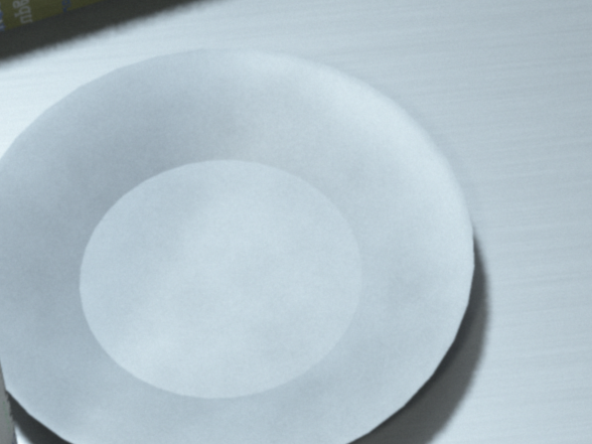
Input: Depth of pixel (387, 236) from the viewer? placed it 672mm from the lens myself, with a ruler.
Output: 672mm
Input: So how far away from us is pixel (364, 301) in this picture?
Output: about 666mm
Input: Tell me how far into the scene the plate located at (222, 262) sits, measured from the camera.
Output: about 674mm
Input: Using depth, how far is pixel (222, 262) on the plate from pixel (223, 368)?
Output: about 27mm
